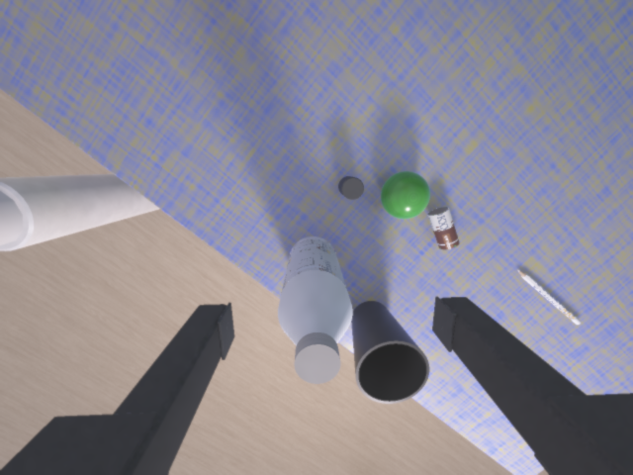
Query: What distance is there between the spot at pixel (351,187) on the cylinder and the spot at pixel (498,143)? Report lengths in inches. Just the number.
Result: 8
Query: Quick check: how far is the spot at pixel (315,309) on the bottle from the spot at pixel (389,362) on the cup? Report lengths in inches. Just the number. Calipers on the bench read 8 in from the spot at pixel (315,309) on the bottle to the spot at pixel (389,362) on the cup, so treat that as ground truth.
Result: 8
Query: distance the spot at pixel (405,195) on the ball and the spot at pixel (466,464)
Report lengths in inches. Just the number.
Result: 75.9
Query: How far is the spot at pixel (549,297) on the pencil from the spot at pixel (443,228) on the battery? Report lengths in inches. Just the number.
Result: 8.1
